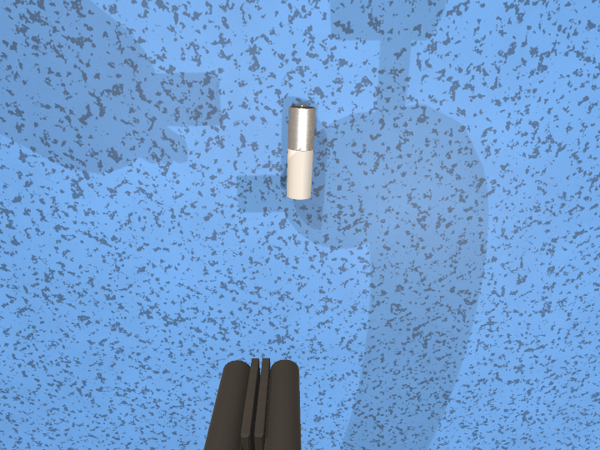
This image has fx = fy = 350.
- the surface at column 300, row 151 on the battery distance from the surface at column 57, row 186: 143 millimeters
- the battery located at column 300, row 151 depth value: 189 millimeters
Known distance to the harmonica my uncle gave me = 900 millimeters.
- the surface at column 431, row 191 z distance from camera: 217 millimeters
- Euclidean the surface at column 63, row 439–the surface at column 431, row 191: 345 millimeters
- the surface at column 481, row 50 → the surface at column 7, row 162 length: 268 millimeters
